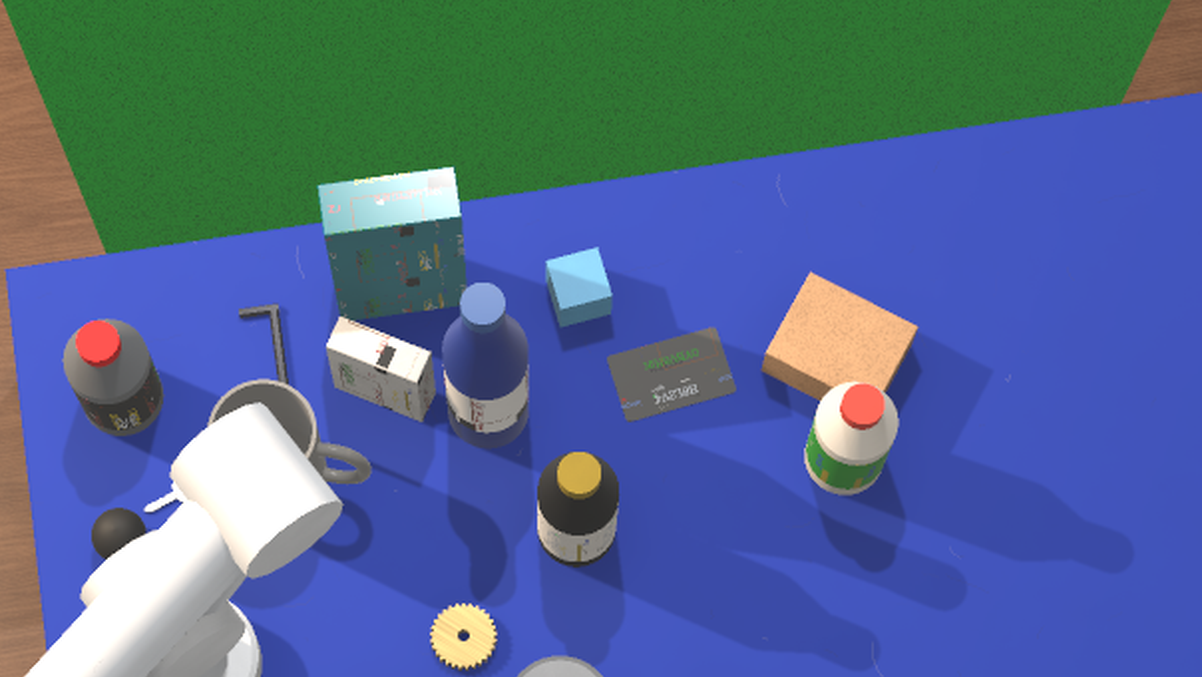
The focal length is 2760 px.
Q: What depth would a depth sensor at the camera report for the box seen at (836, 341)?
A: About 2.03 meters
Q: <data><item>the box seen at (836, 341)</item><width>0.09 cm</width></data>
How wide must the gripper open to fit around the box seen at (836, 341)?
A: I think there's been a mix-up: it looks like 0.09 meters, not 0.09 cm.
